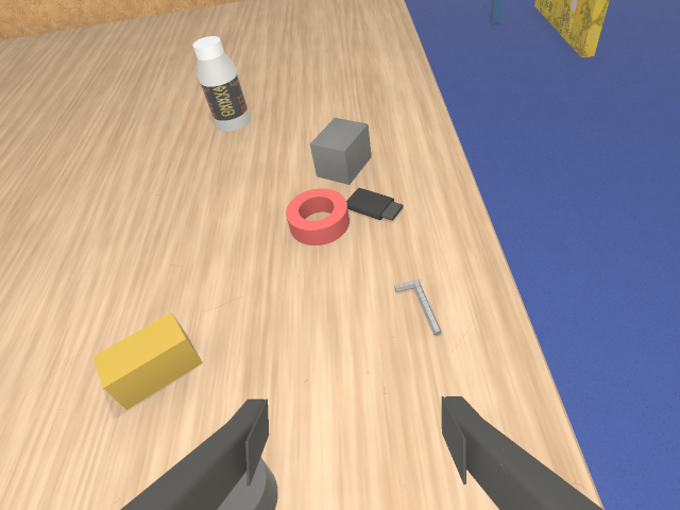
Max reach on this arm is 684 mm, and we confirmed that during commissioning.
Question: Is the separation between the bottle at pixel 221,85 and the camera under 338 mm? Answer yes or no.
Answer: no

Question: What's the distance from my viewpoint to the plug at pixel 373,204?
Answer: about 422 mm

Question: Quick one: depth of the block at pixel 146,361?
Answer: about 309 mm

